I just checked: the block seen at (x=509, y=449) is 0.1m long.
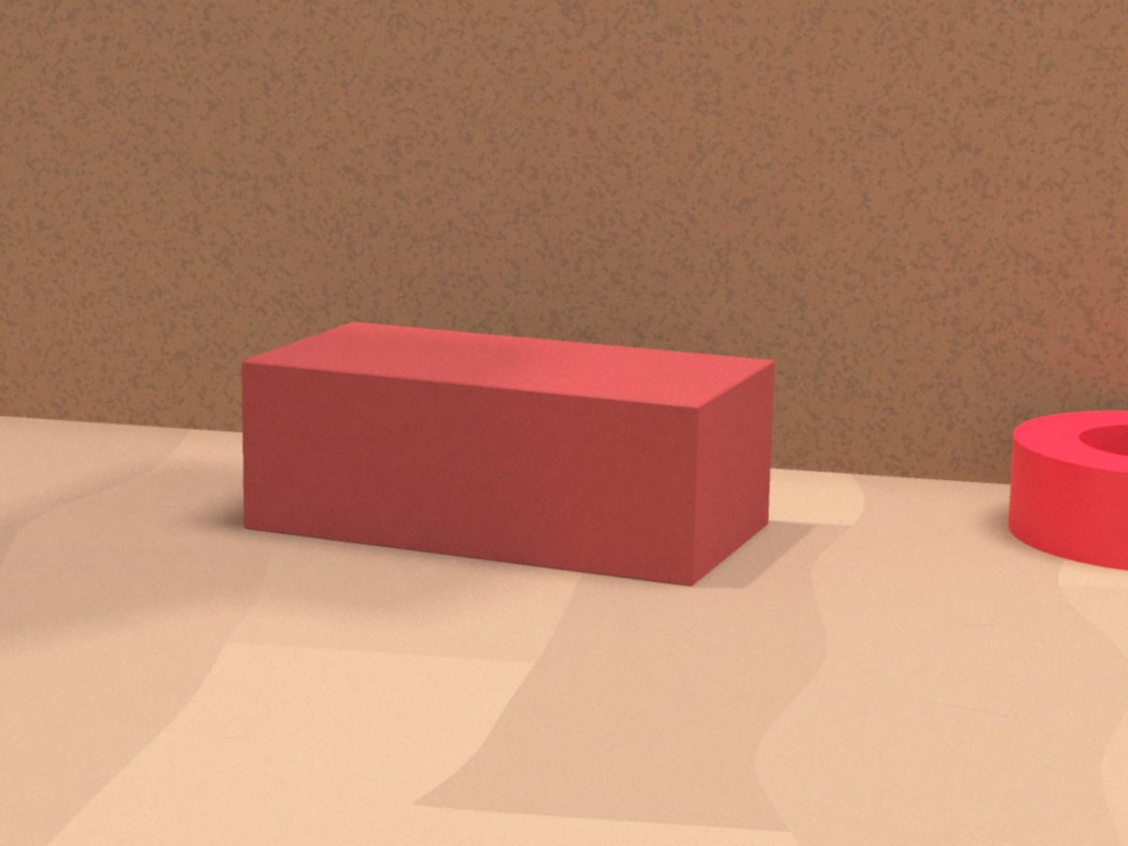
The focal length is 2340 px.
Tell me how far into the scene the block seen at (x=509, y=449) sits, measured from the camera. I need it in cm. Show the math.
True size ≈ 10.0 cm (your figure)
Edge pixels: (242, 428), (769, 476)
Apparent size = √((769 − 242)² + (476 − 428)²) = 529 px
Depth = focal length × true size ÷ apparent size = 2340 × 10.0 ÷ 529 = 44.2 cm
